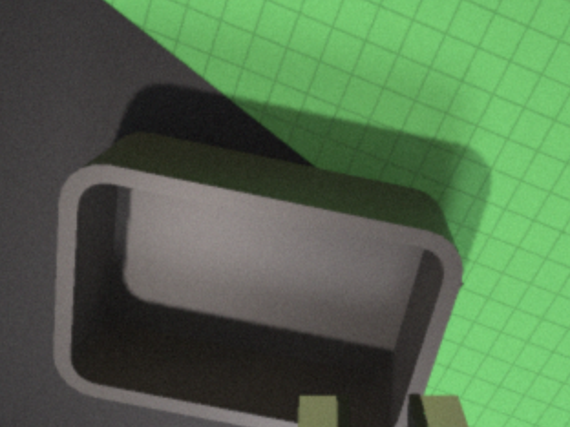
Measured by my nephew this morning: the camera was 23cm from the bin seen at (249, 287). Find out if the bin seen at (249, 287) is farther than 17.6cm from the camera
yep
